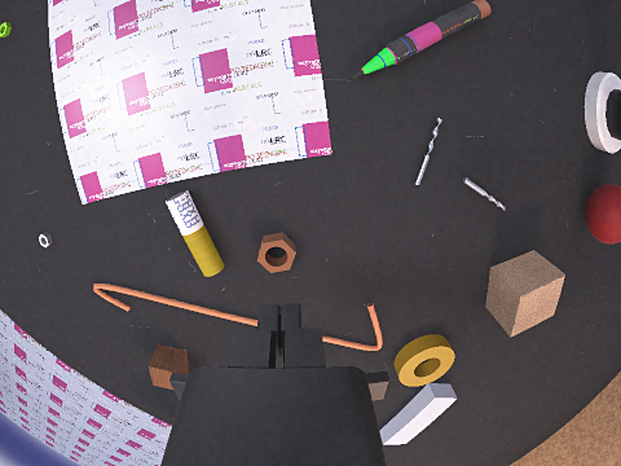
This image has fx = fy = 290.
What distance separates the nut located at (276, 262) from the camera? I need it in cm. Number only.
22.5
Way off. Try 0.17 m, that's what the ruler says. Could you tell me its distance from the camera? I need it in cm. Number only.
17
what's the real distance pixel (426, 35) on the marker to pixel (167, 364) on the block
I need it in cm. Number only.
26.4
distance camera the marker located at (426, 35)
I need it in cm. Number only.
11.8
